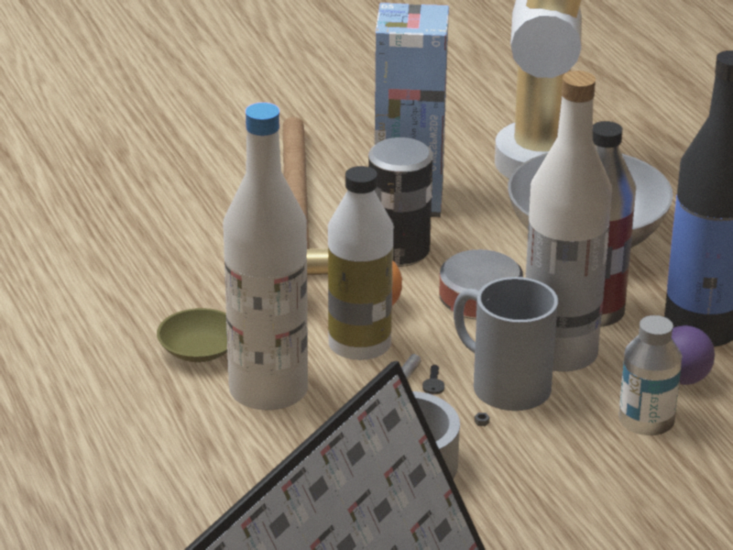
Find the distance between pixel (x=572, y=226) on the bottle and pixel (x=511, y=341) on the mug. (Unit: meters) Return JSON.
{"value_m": 0.12}

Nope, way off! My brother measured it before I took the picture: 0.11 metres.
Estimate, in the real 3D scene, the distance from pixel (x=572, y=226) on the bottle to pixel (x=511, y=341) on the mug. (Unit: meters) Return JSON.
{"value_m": 0.11}

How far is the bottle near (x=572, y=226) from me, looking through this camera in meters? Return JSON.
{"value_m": 1.77}

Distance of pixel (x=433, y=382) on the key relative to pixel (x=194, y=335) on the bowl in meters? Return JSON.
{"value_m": 0.23}

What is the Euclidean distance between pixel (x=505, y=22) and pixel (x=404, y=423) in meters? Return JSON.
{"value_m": 0.96}

